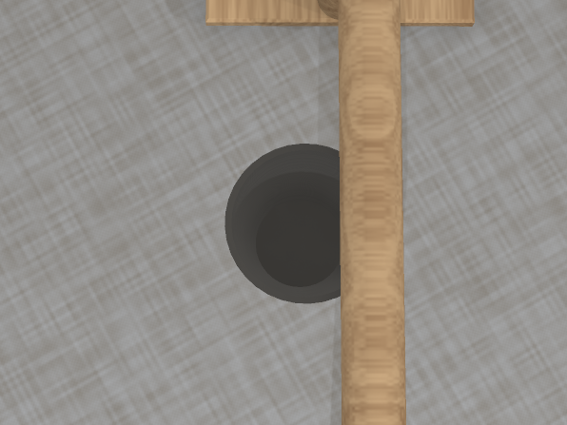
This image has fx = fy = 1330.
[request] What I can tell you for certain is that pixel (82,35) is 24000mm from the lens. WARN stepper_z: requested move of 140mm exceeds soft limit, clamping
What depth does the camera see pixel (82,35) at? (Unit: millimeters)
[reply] I think there's been a mix-up: it looks like 795mm, not 24000mm.
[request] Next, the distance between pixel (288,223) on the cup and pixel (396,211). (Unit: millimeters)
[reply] Approximately 110mm.
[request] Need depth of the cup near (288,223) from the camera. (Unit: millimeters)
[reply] The camera is 672mm from the cup near (288,223).
